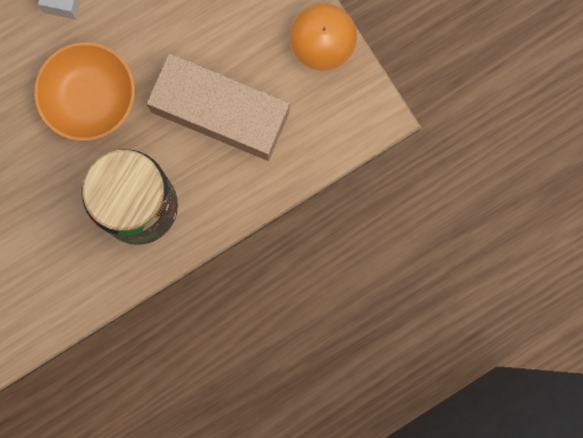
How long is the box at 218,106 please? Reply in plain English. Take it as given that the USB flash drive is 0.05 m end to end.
That's around 0.13 m.
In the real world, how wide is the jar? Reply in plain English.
That'd be about 0.08 m.
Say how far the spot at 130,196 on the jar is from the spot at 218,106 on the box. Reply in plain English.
That's roughly 0.15 m.
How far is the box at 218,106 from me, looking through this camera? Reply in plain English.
About 1.32 m from the camera.
